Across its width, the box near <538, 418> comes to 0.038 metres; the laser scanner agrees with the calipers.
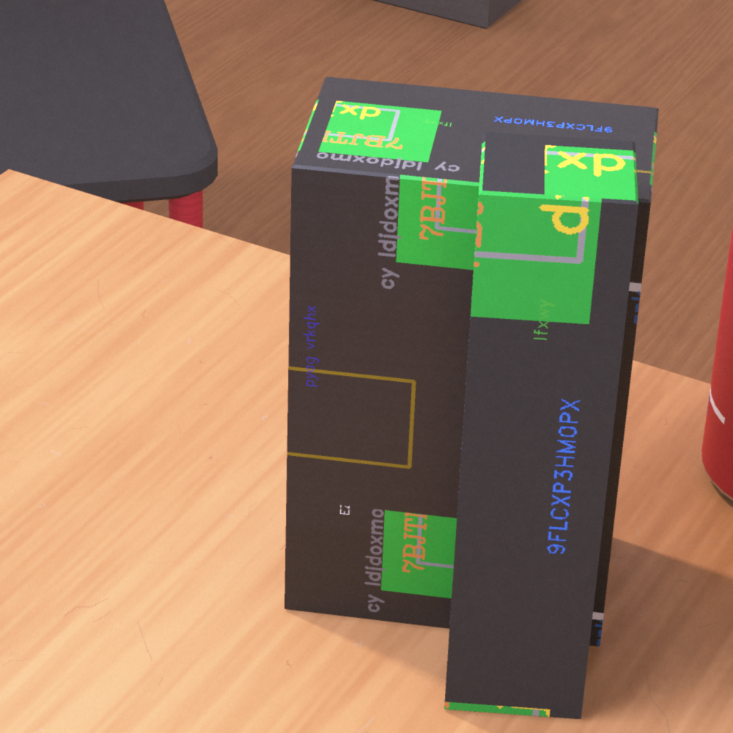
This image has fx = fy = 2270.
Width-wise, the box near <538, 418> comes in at 0.038 metres.
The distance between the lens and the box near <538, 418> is 0.575 metres.
